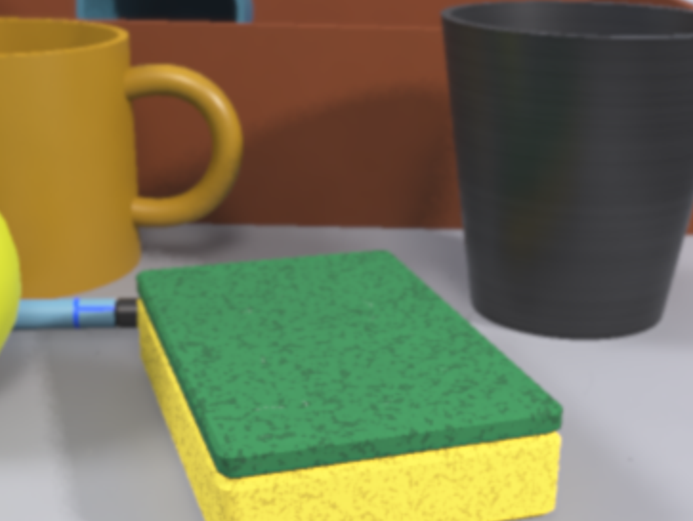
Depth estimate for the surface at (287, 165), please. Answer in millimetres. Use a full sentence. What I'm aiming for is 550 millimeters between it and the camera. The z-distance from the camera to the surface at (287, 165) is 450mm.
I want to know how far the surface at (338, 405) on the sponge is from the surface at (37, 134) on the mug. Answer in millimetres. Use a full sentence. As the crow flies, the surface at (338, 405) on the sponge to the surface at (37, 134) on the mug is 163mm.
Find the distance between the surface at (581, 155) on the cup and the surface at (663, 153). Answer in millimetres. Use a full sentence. The straight-line distance between the surface at (581, 155) on the cup and the surface at (663, 153) is 24mm.
